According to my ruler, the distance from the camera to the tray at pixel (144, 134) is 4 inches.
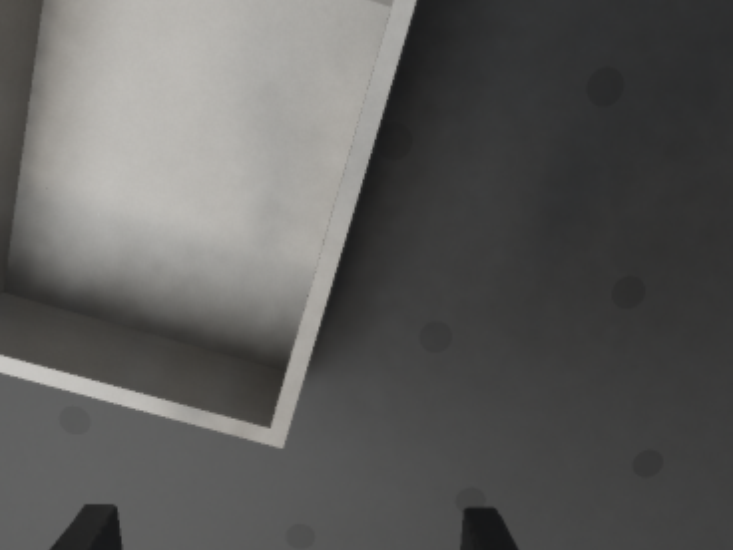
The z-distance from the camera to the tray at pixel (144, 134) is 4 inches.
